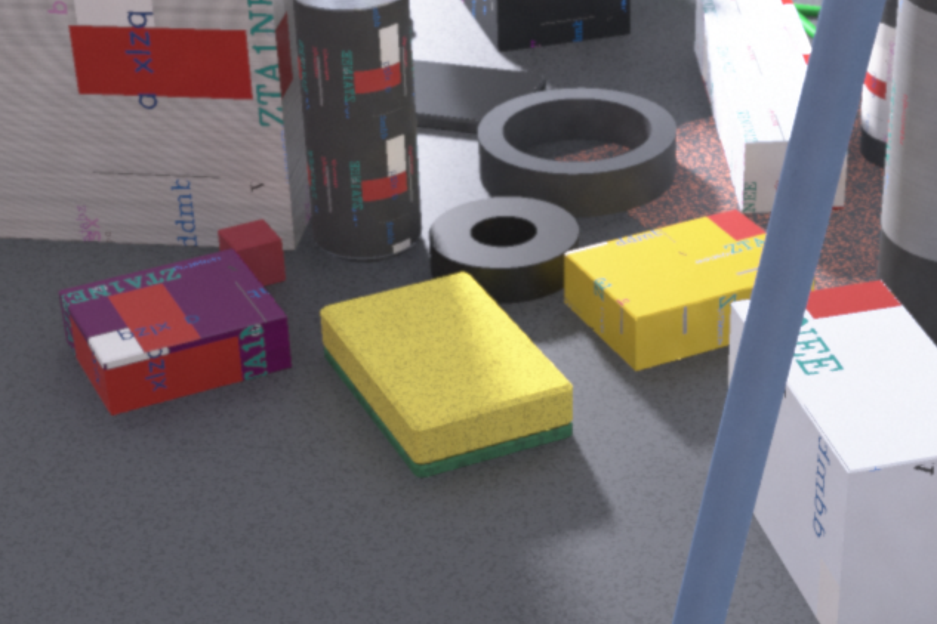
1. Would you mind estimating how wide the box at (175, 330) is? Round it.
0.09 m
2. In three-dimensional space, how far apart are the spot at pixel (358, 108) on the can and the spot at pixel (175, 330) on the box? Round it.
0.14 m
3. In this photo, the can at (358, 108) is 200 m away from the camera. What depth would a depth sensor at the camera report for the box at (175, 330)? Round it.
0.9 m
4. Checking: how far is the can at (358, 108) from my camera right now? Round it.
It looks closer to 0.95 m, so I'd double-check that 200 m.
